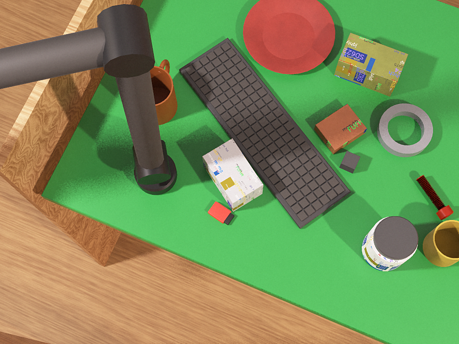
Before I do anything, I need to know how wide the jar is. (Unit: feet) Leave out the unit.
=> 0.3
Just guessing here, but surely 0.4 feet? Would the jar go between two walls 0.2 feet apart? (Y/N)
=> N.
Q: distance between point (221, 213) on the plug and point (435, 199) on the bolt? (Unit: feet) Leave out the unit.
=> 1.4
